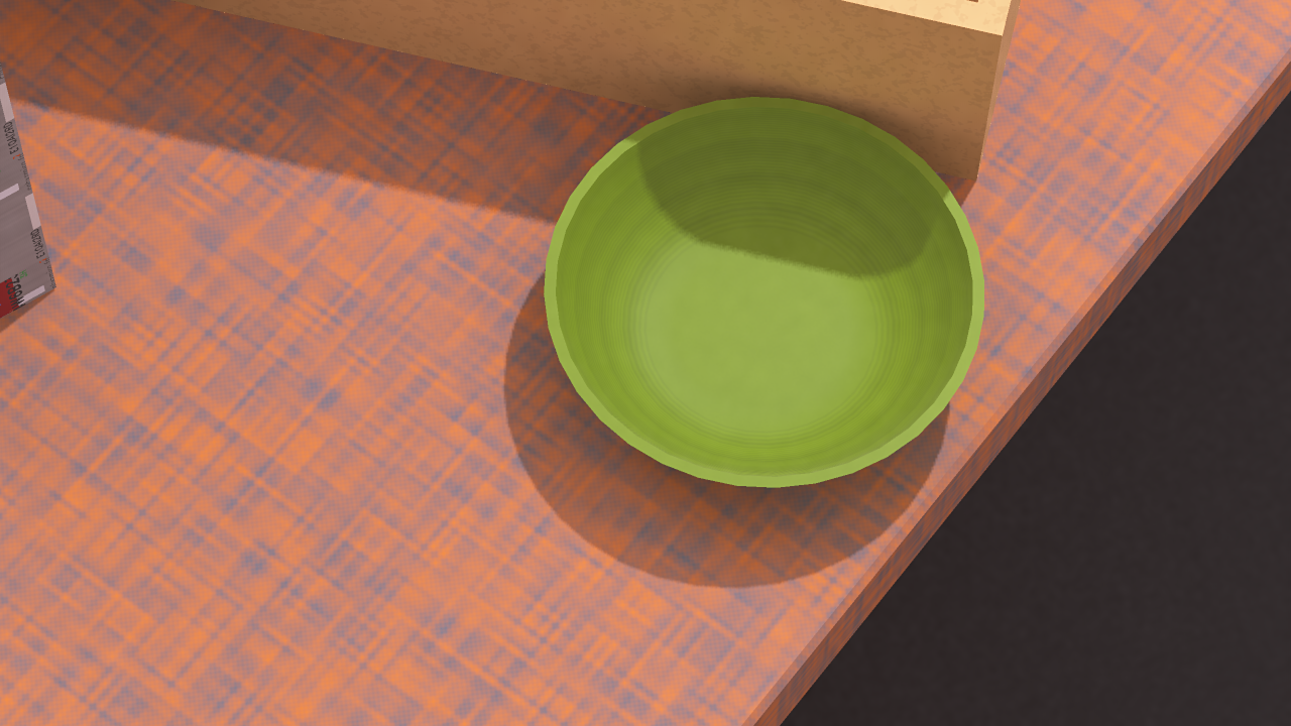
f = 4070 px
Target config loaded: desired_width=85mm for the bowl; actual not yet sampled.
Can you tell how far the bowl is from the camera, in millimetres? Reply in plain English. Along the camera's viewing axis, the bowl is 1070mm out.
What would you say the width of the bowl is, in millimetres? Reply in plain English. For the bowl, the width is 113mm.
